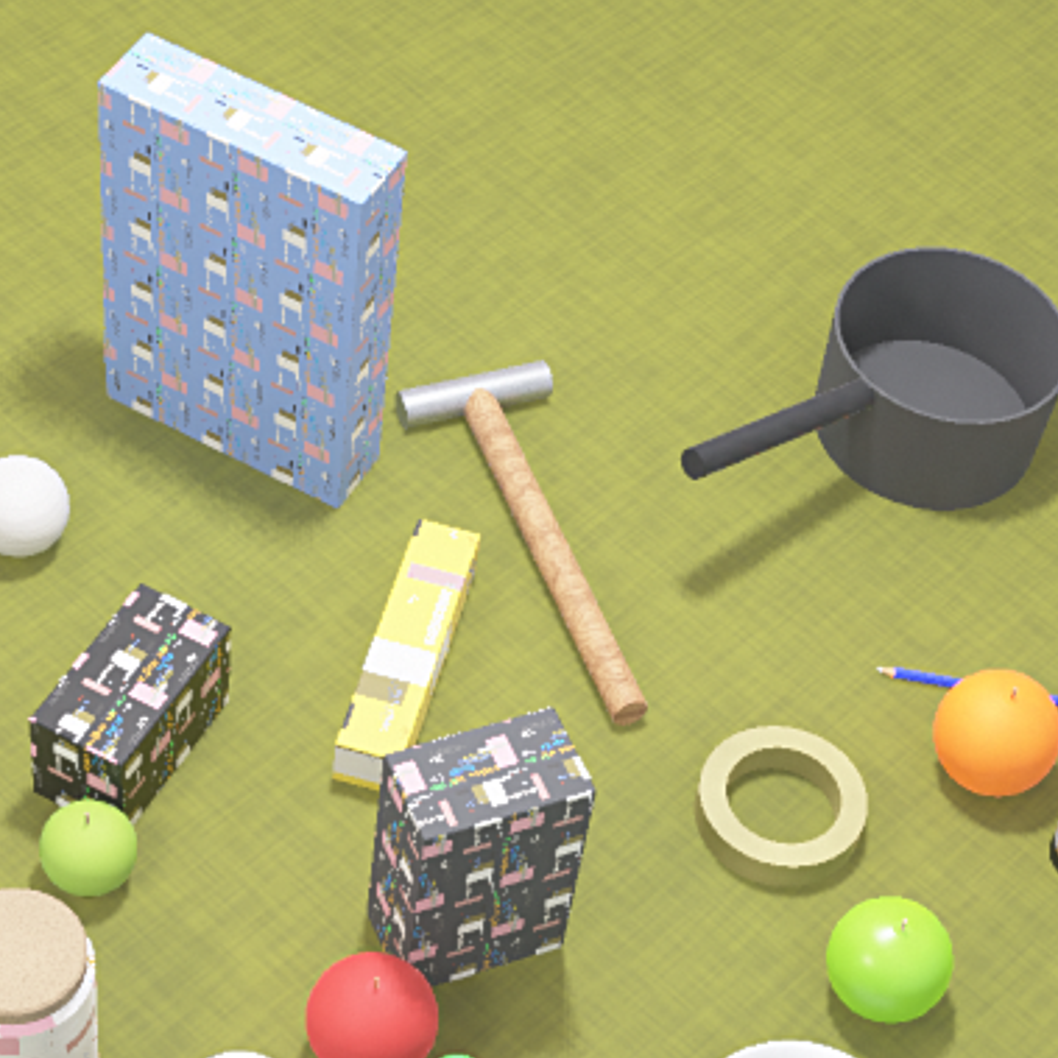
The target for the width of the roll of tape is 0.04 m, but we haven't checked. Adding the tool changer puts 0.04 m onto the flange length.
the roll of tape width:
0.11 m.
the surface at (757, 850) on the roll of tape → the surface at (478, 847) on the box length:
0.24 m.
